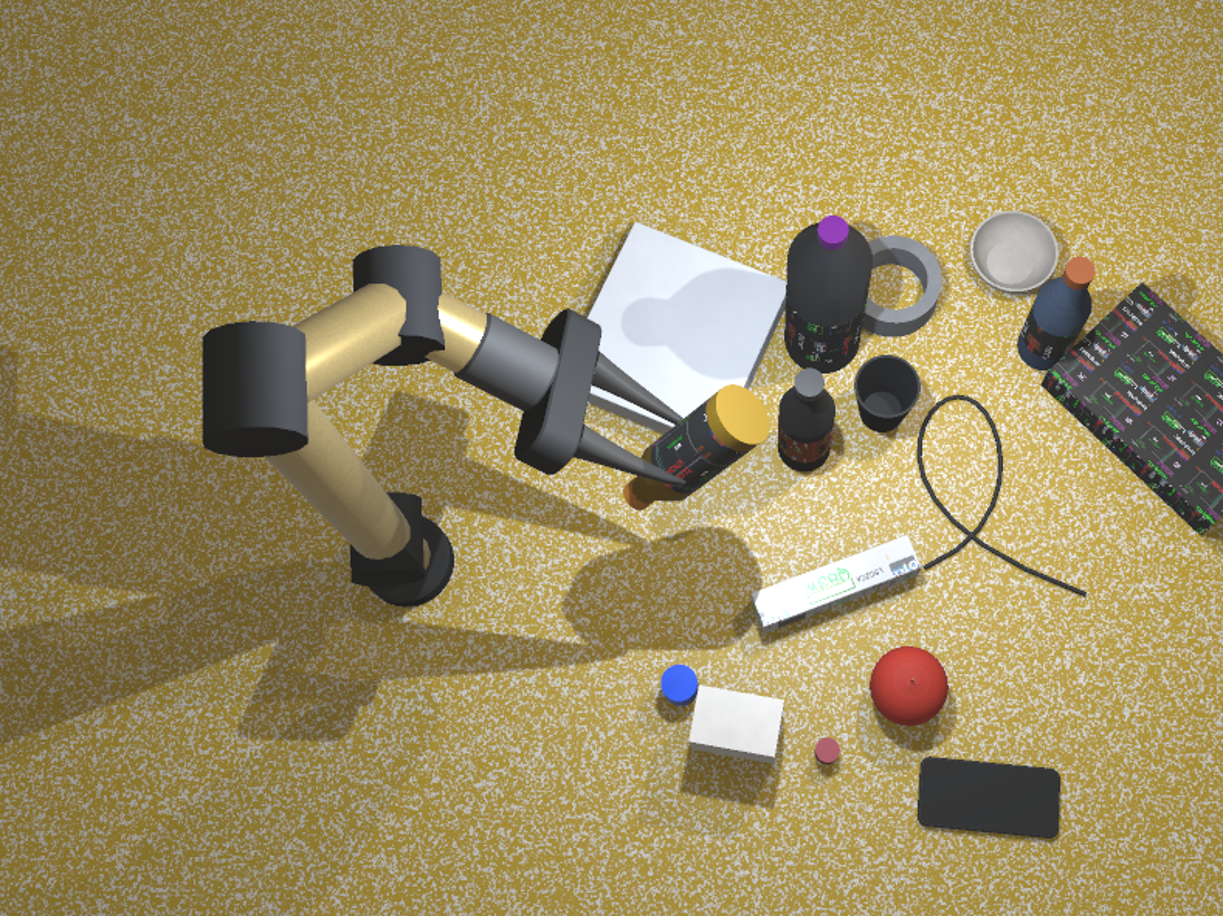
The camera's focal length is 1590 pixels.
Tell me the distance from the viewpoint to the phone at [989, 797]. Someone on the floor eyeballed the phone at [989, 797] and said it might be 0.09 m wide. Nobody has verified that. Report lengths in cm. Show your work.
Real span ~ 6.9 cm
Opposite edges: (985, 830), (992, 762)
Span in pixels = sqrt((992 - 985)**2 + (830 - 762)**2) = 68 px
Depth = focal length * real span / span in pixels = 1590 * 6.9 / 68 = 161.3 cm
